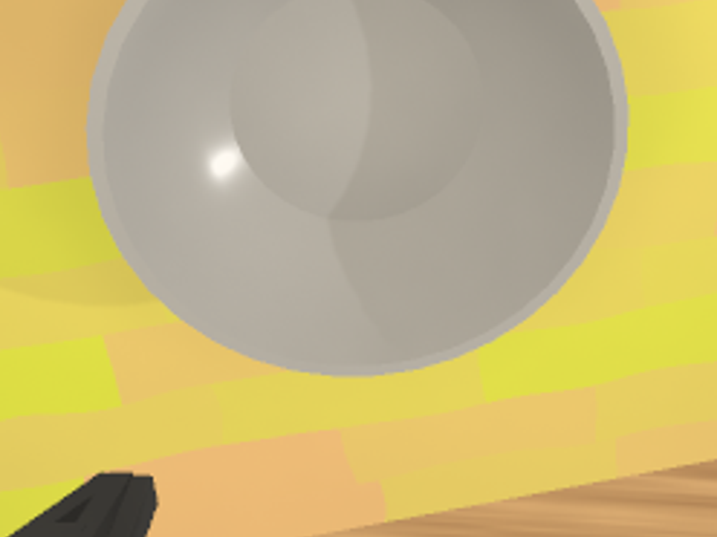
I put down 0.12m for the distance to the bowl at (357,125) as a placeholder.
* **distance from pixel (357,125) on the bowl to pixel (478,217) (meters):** 0.036
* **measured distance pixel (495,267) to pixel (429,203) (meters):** 0.023
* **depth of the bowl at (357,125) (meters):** 0.231
